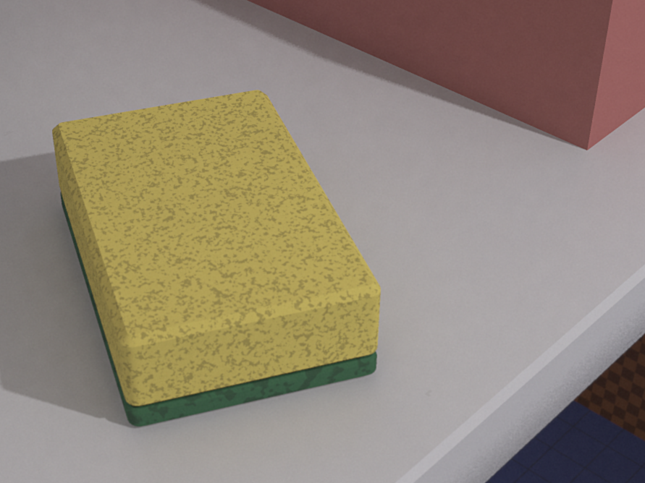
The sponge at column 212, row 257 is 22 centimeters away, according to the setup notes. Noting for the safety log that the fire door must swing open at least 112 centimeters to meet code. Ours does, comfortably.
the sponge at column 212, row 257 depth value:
22 centimeters
